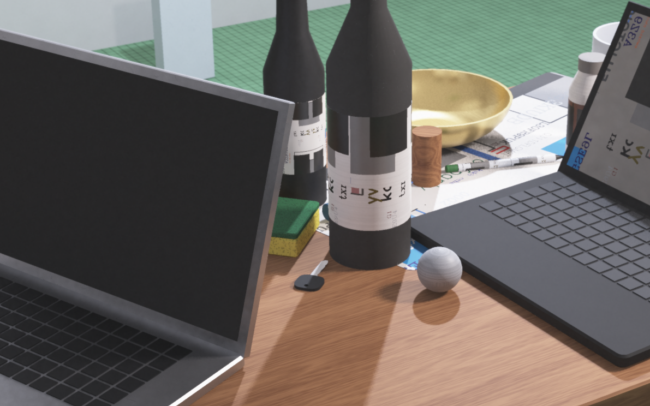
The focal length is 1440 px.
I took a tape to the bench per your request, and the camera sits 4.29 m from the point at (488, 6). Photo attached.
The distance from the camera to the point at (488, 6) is 4.29 m.
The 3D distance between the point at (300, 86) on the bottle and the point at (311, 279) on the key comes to 0.19 m.
